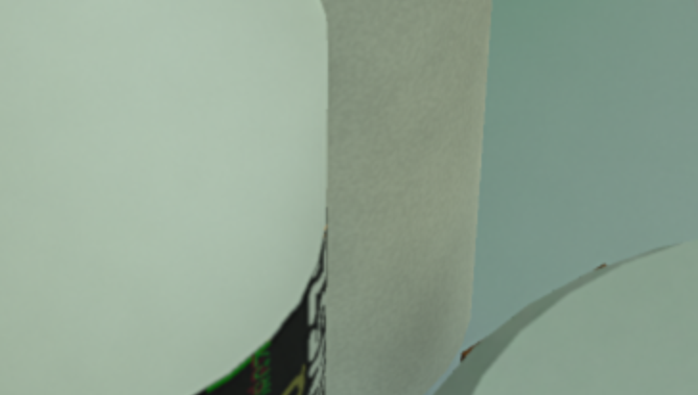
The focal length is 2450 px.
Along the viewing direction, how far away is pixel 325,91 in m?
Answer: 0.191 m
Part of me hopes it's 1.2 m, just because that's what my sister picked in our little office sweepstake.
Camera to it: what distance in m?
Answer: 0.191 m
